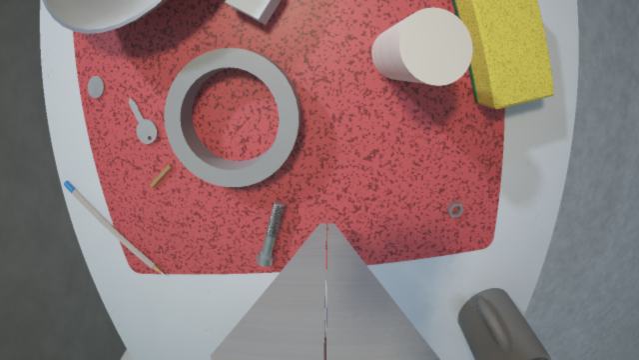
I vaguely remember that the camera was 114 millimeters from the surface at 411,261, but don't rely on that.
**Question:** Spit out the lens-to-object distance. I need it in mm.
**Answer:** Approx. 286 millimeters.

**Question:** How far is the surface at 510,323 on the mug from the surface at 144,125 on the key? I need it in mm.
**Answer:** Approx. 381 millimeters.

